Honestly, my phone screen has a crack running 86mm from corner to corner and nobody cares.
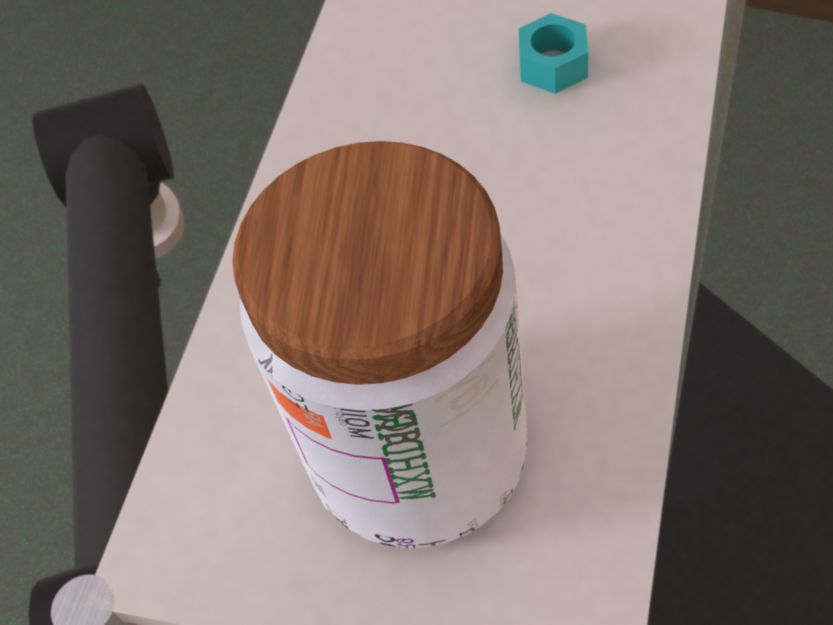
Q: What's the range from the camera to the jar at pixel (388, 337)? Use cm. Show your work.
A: Actual size: about 6.2 cm
Edges: (267, 386), (517, 303)
Apparent size = sqrt((517 - 267)^2 + (386 - 303)^2) = 263 px
Focal length: about 1130 px
Depth = focal length * actual size / apparent size = 1130 * 6.2 / 263 = 26.6 cm
